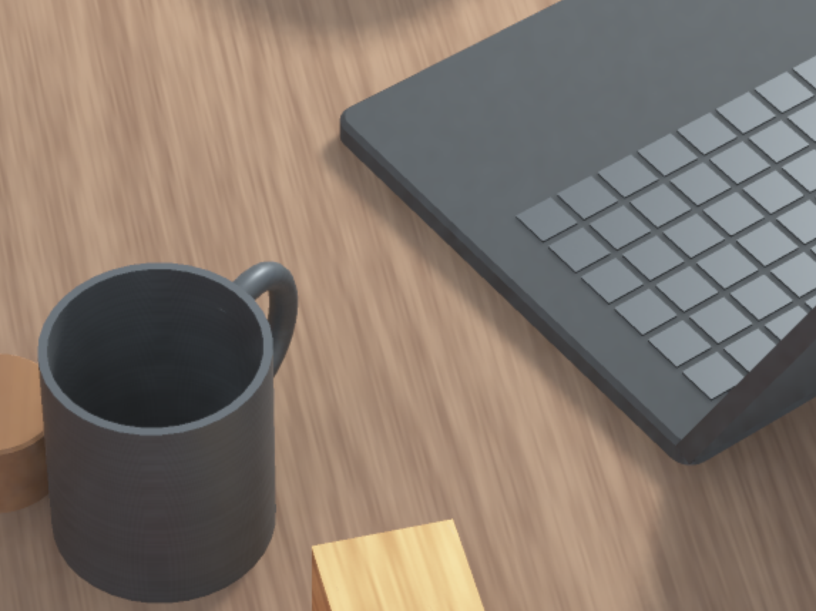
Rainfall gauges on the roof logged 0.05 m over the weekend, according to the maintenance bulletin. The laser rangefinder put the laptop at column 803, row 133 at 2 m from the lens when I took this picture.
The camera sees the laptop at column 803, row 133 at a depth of 2 m.
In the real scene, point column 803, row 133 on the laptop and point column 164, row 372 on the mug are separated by 0.37 m, point to point.
